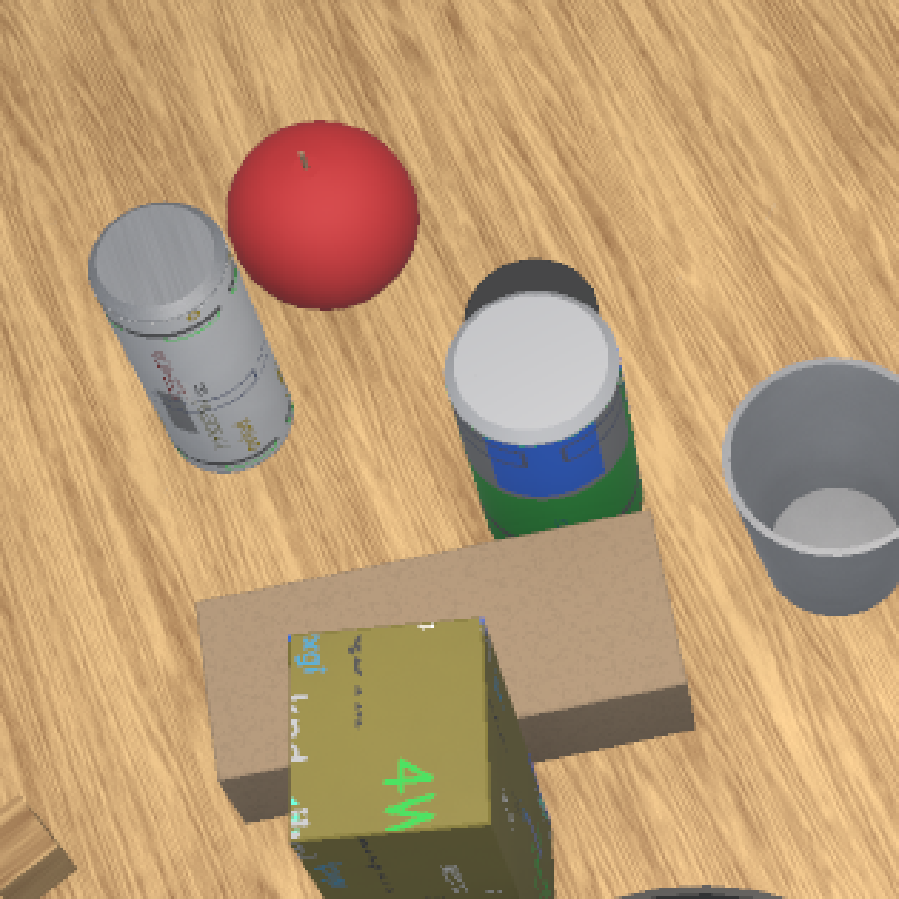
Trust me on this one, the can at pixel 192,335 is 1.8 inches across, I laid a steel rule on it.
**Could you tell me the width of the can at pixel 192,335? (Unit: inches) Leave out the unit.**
1.8

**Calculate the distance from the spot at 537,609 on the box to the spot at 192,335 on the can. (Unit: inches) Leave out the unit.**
6

